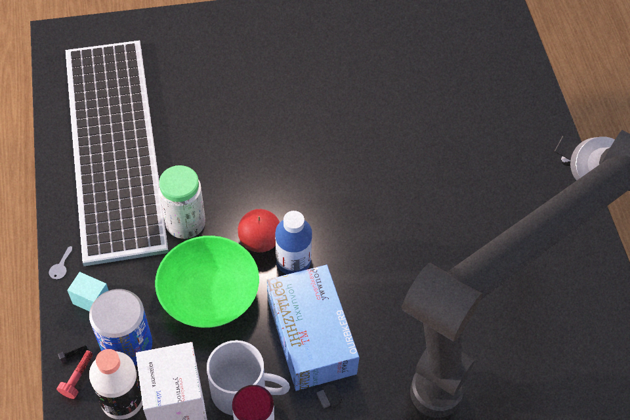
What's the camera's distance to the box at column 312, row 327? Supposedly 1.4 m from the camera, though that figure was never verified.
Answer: 1.39 m.
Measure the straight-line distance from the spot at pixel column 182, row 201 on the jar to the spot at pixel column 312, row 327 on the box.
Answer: 0.27 m.
